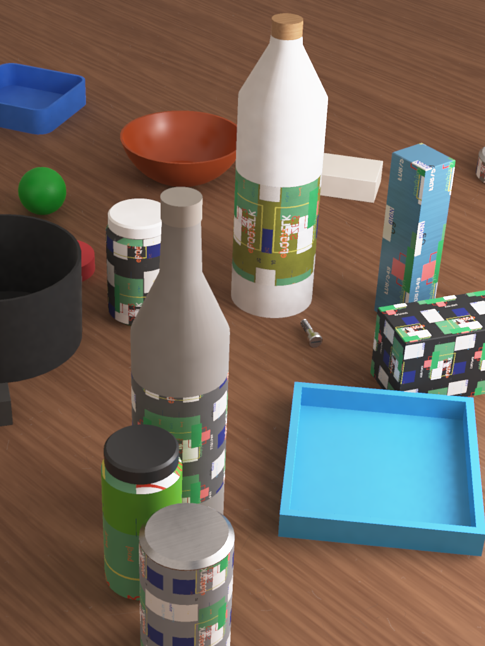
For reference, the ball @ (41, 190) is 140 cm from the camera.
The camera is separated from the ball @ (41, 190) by 140 cm.
